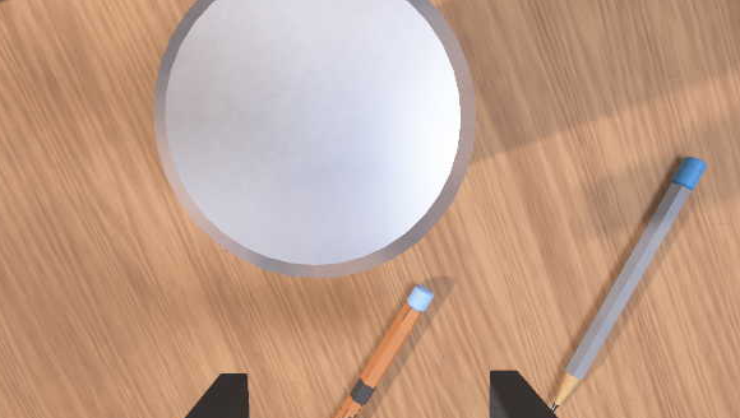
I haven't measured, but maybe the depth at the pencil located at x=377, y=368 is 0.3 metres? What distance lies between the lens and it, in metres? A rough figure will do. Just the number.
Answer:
0.22
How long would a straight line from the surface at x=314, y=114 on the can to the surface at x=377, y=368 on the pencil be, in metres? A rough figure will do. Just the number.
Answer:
0.16
